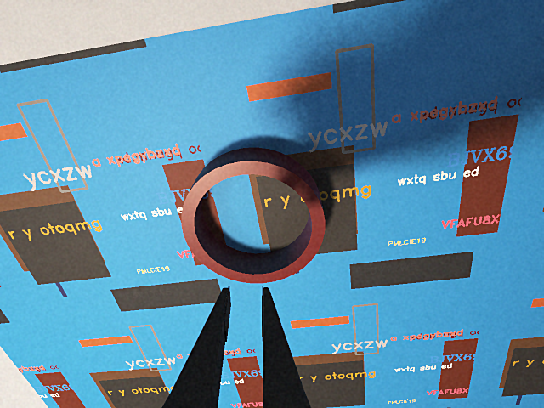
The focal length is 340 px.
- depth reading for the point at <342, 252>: 25.7 cm.
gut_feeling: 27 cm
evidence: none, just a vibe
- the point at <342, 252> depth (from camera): 25.7 cm.
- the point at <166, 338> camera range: 30.8 cm.
